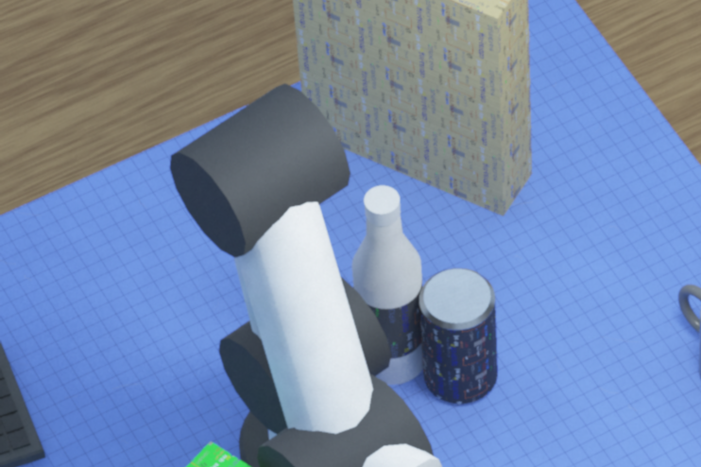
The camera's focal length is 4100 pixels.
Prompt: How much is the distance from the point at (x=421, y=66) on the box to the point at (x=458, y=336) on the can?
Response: 0.26m.

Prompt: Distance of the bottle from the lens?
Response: 3.52m.

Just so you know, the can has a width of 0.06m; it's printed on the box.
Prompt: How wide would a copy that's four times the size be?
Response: 0.24m.

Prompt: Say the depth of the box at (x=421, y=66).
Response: 3.36m.

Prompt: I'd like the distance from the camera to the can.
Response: 3.28m.

